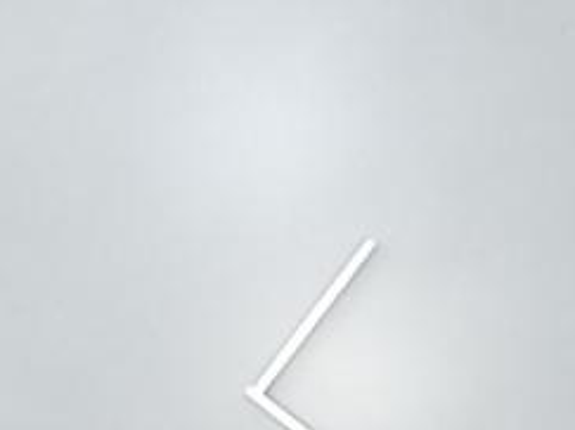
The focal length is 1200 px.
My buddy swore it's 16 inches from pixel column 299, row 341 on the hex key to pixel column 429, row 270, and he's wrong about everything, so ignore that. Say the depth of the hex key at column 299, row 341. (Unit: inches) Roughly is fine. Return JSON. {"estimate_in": 15}
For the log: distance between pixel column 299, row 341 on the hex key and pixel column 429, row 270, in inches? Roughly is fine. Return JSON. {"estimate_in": 2}
